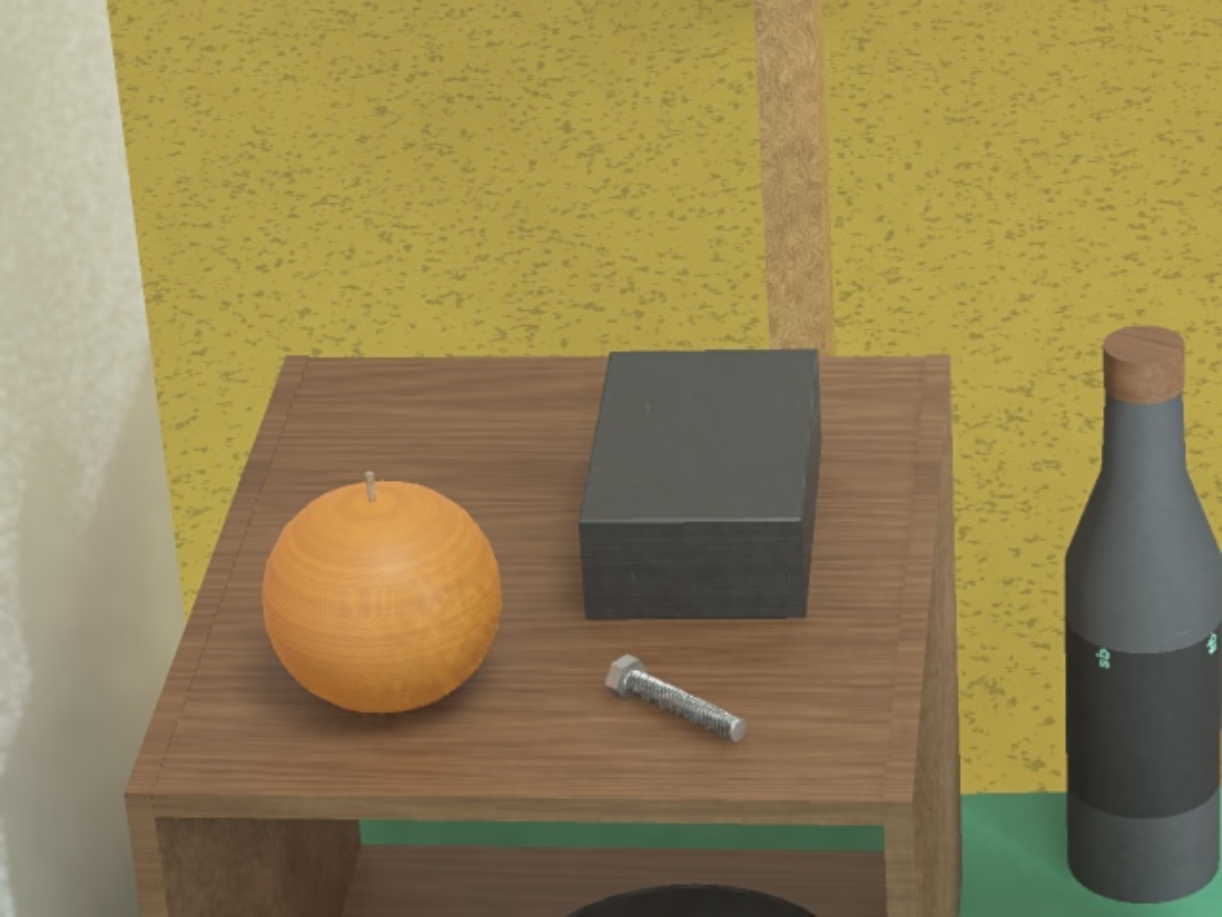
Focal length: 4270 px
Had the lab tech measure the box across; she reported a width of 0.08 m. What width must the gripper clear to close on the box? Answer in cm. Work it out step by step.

Physical size = 8.0 cm (from the question)
No estimate is needed, so the answer is 8.0 cm.
